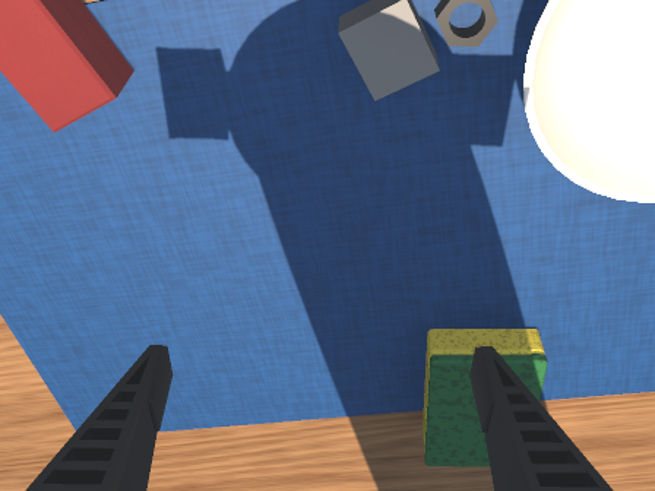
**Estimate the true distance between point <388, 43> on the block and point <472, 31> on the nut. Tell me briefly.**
Looks like 3.3 centimeters.

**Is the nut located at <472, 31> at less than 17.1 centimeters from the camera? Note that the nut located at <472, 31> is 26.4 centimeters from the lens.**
no

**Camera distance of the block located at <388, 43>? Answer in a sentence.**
The camera is 25.6 centimeters from the block located at <388, 43>.

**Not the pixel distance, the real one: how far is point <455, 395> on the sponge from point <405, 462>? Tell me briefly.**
10.6 centimeters

